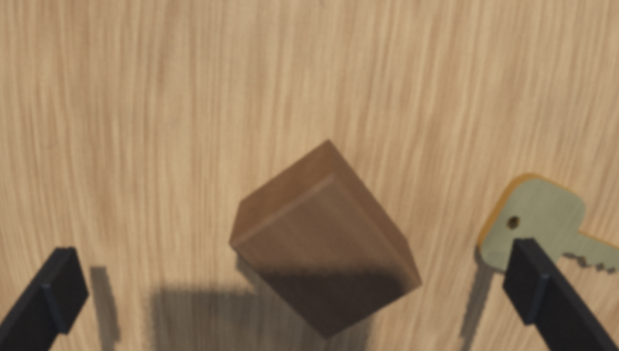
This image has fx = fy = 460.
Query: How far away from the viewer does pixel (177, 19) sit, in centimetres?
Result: Around 9.1 cm
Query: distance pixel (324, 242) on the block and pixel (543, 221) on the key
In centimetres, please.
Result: Around 6.1 cm
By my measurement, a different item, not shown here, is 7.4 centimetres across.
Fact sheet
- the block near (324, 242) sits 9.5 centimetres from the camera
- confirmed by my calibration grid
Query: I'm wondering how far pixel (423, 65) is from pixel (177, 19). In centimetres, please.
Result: Around 5.8 cm
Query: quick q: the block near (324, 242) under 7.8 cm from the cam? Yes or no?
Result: No
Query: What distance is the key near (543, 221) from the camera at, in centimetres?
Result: Around 11.6 cm
